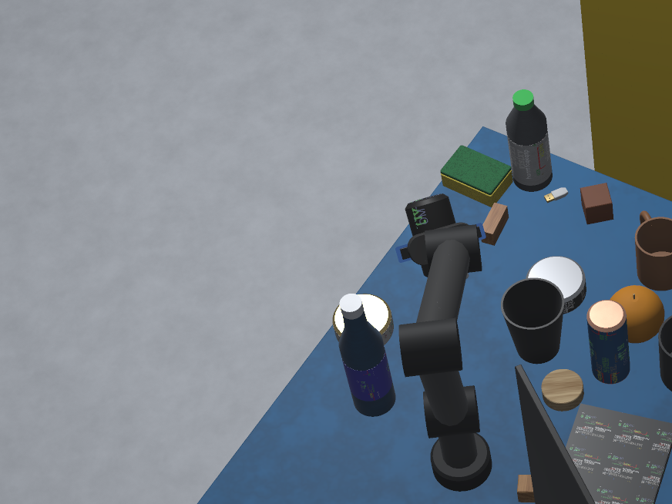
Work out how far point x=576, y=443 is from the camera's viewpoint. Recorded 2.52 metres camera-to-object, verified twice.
2.52 metres
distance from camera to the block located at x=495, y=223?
around 2.73 metres
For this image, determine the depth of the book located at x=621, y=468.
around 2.49 metres
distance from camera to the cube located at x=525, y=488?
around 2.48 metres
